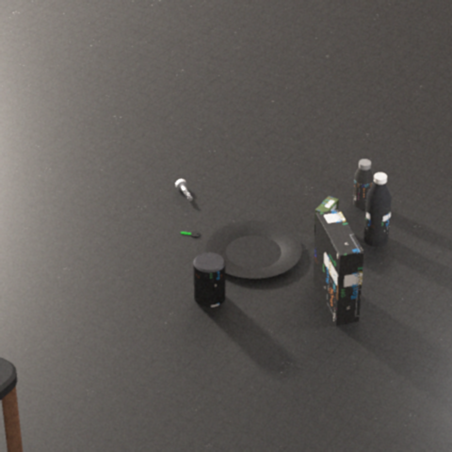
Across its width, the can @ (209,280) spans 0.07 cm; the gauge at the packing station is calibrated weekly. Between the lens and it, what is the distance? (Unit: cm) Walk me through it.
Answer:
0.07 cm can't be right, so I'll go by the picture.
True size ~ 7.1 cm
Endpoints: (194, 280), (225, 280)
Size in pixels = 225 - 194 = 31 px
Focal length ~ 1510 px
Distance from the camera = focal length * true size / size in pixels = 1510 * 7.1 / 31 = 345.8 cm
